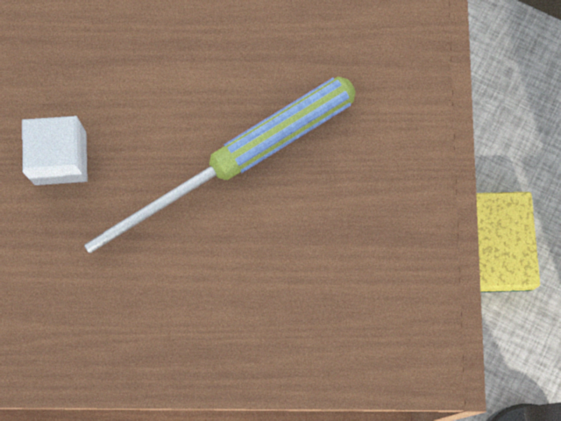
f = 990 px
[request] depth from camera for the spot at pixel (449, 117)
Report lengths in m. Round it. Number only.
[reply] 0.45
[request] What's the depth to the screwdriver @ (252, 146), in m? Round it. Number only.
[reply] 0.43
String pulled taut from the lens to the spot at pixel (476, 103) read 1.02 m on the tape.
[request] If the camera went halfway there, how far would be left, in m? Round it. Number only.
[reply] 0.51
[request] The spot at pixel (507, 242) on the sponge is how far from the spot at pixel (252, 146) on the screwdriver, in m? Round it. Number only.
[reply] 0.57
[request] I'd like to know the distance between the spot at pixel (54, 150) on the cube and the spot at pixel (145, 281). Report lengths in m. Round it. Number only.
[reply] 0.07
